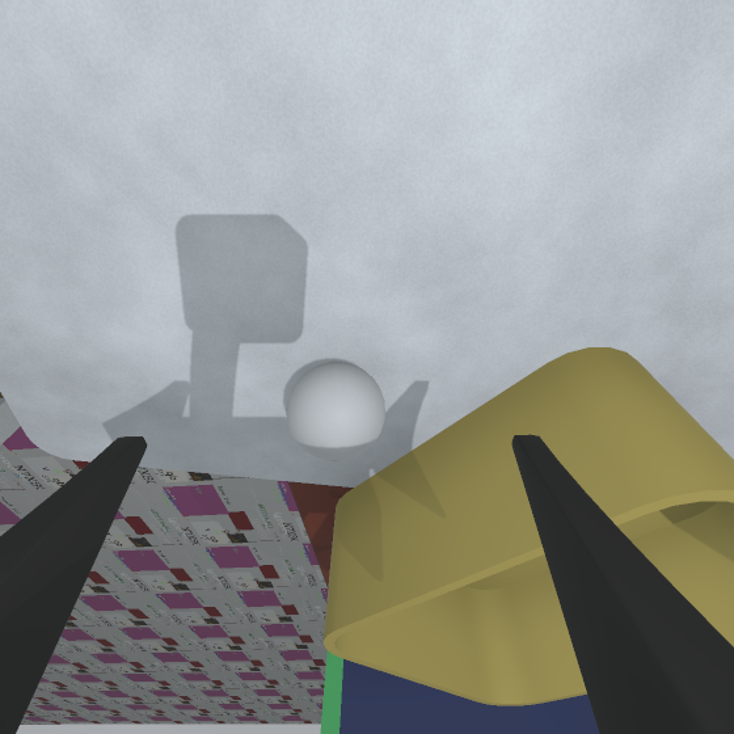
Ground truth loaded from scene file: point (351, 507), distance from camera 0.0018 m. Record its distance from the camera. Roughly 0.205 m. The 0.0018 m figure must have the wrong number or unit.
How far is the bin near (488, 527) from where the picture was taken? 0.136 m
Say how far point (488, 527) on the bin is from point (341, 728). 0.366 m
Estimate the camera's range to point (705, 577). 0.203 m
